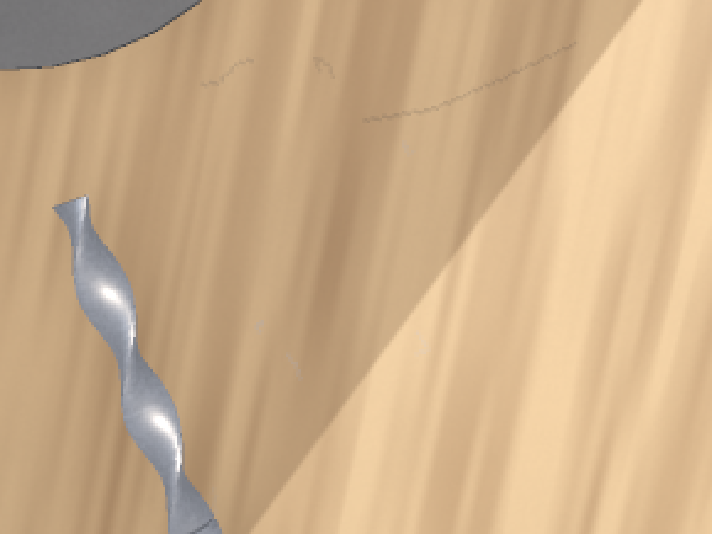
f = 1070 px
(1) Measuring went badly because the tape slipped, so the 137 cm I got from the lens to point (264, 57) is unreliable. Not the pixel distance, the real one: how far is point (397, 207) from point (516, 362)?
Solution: I'd say 3 cm.
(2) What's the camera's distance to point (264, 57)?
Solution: 16 cm or so.
